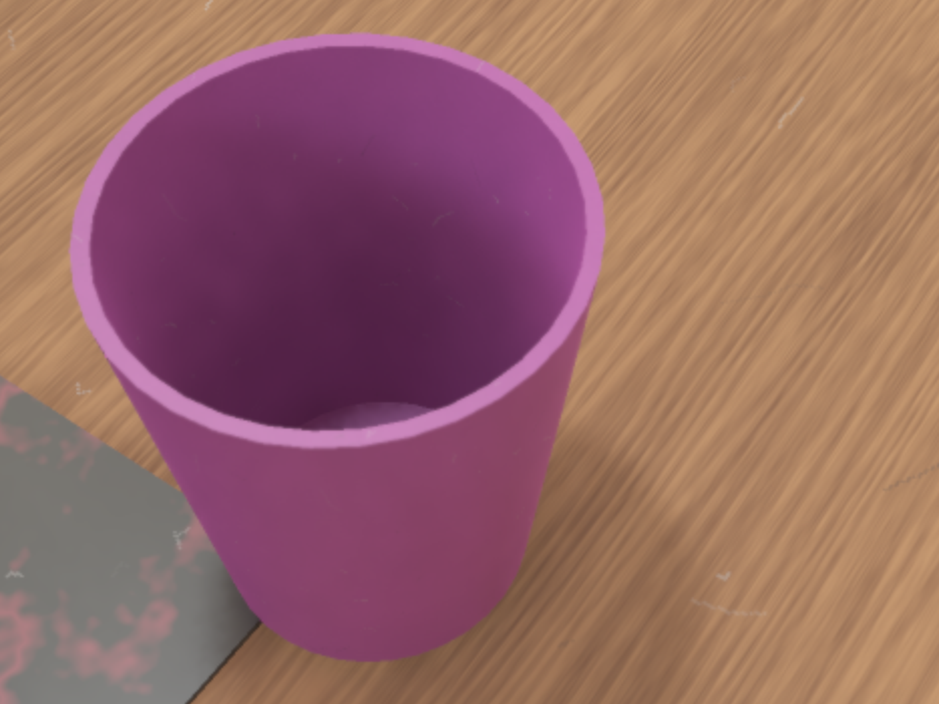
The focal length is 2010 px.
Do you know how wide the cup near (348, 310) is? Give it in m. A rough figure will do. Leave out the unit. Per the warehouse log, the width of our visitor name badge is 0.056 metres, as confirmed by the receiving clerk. 0.08
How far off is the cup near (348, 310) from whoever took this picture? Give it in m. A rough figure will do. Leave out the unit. 0.4
